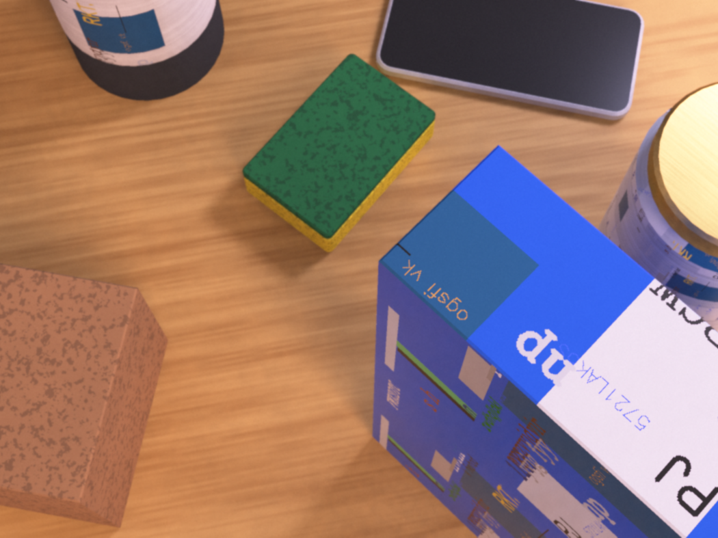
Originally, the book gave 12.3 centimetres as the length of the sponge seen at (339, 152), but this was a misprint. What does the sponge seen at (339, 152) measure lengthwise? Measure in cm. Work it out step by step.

Depth ≈ 62.9 cm
Opposite edges: (281, 217), (396, 84)
Apparent size = √((396 - 281)² + (217 - 84)²) = 176 px
Focal length ≈ 1150 px
Real size = depth × apparent size / focal length = 62.9 × 176 / 1150 = 9.6 cm
